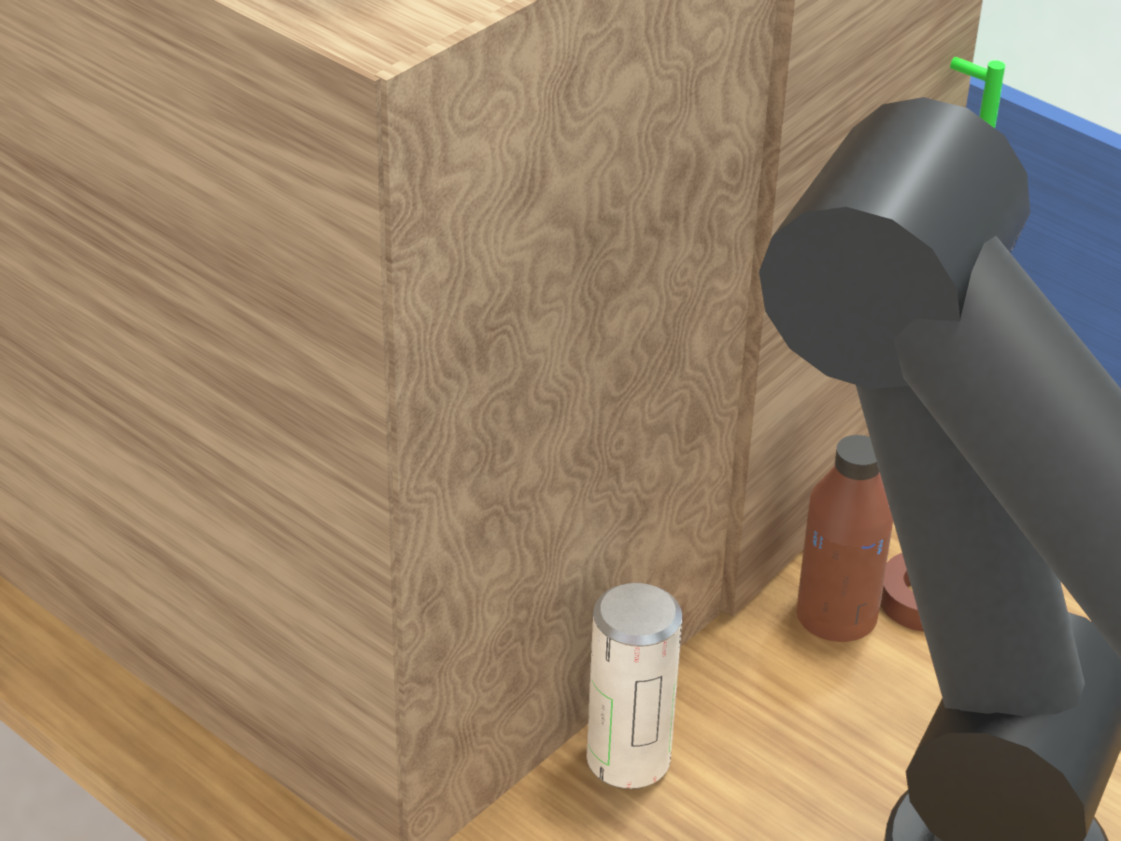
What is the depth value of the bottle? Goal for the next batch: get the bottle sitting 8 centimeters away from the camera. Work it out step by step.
True span ≈ 5.4 cm
Edge pixels: (805, 532), (888, 543)
Span in pixels = sqrt((888 - 805)^2 + (543 - 532)^2) = 84 px
Focal length ≈ 2270 px
Distance = focal length * true span / span in pixels = 2270 * 5.4 / 84 = 145.9 cm
